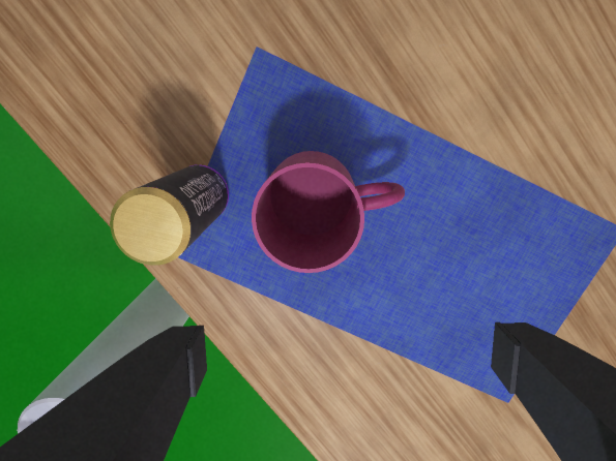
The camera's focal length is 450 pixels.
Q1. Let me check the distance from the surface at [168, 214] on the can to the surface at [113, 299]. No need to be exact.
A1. 131 cm.

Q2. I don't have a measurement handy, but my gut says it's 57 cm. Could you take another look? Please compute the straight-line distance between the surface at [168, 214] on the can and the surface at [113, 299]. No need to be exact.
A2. 131 cm.

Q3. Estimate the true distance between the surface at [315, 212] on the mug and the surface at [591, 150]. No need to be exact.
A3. 25 cm.

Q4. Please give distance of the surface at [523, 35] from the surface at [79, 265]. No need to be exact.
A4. 142 cm.

